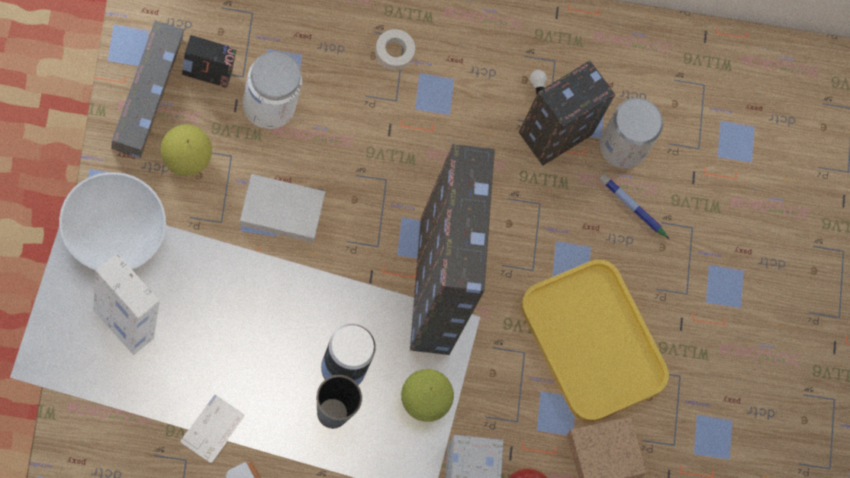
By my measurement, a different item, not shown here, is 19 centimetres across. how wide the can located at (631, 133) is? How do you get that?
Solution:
Distance ≈ 379.5 cm
Endpoints: (610, 120), (652, 145)
Apparent size = √((652 − 610)² + (145 − 120)²) = 49 px
Focal length ≈ 2600 px
Real size = distance × apparent size / focal length = 379.5 × 49 / 2600 = 7.2 cm
